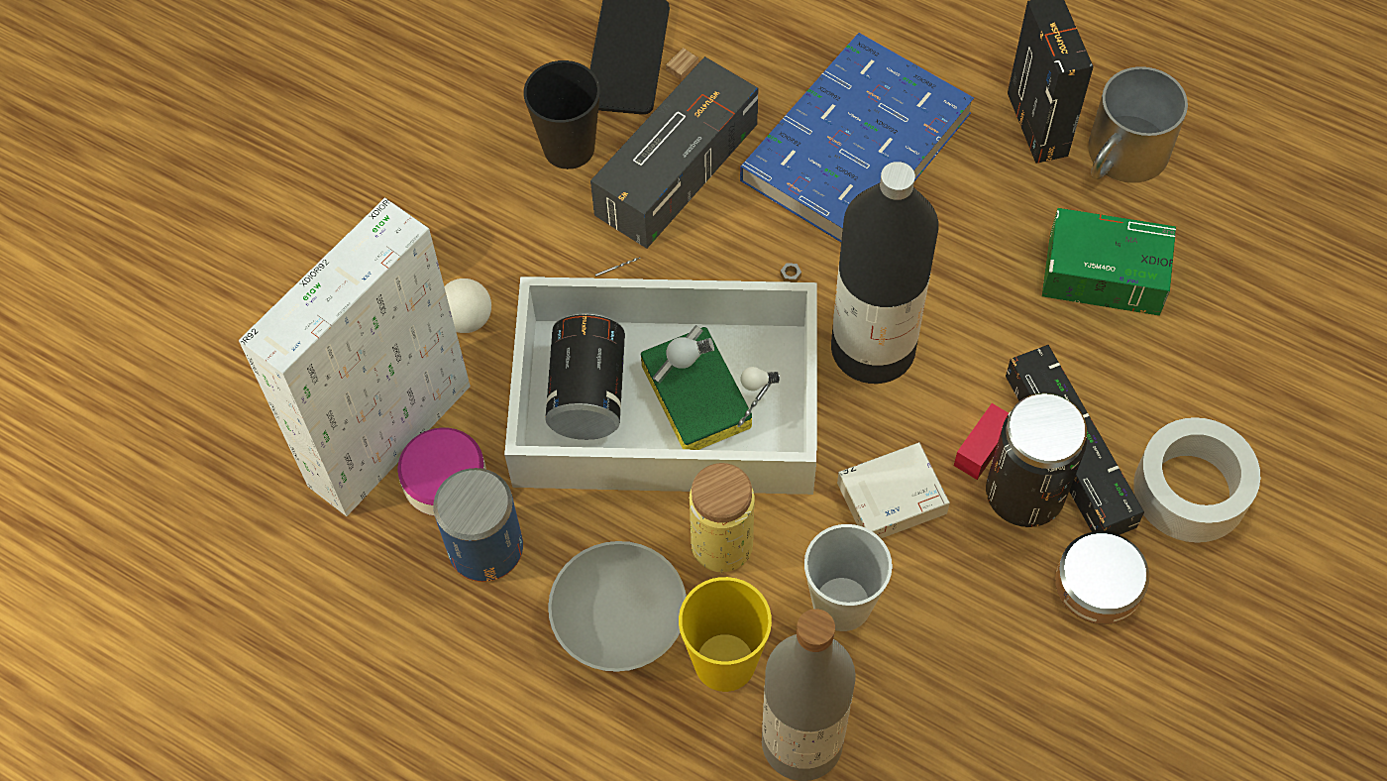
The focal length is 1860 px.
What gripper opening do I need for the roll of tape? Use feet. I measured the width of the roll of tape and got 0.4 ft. 0.4 ft
